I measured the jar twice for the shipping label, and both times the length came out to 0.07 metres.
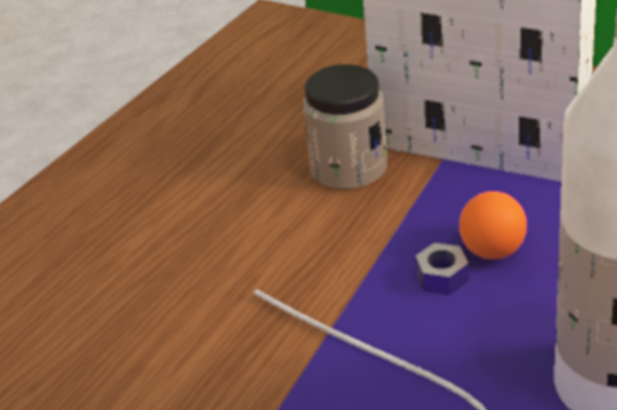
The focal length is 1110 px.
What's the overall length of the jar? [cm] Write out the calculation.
True span ≈ 7.0 cm (your figure)
There's nothing to calculate: the length is 7.0 cm.
